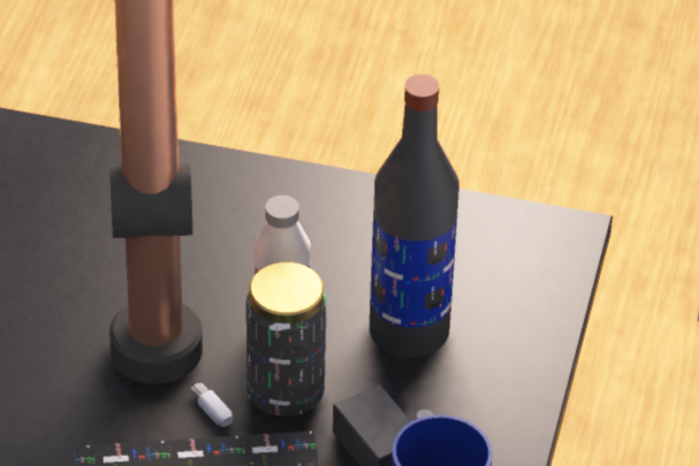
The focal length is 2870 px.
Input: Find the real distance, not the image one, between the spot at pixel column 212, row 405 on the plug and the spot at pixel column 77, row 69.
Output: Looks like 1.69 m.
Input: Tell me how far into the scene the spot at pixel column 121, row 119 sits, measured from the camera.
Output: It's about 2.48 m away.
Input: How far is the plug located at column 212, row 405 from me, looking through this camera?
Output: The camera is 2.61 m from the plug located at column 212, row 405.
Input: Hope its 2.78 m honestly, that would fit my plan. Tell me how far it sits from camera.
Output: Somewhere near 2.61 m.
